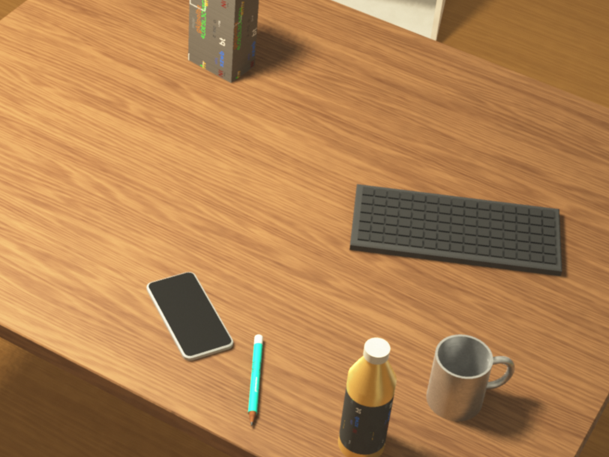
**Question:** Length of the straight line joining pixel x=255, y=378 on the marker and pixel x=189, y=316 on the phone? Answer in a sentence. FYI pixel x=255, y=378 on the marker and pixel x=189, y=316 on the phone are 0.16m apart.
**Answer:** The segment joining pixel x=255, y=378 on the marker and pixel x=189, y=316 on the phone has a length of 0.16m.

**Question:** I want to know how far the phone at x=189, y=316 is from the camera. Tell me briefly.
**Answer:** The camera is separated from the phone at x=189, y=316 by 2.22m.

